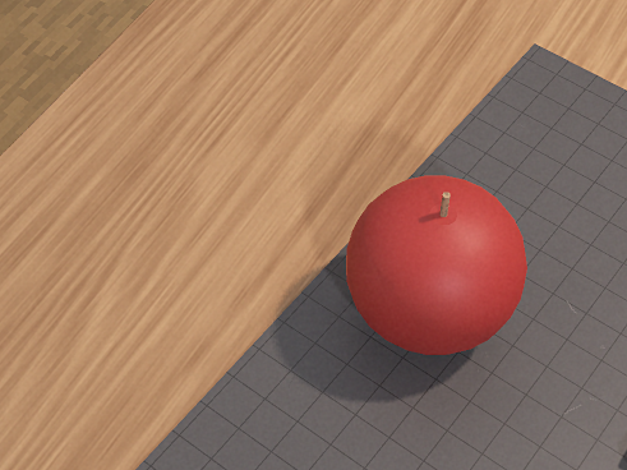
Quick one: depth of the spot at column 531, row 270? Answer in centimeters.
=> 44.5
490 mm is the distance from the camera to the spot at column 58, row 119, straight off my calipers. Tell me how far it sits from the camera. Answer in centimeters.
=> 49
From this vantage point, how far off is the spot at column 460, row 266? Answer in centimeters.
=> 38.1
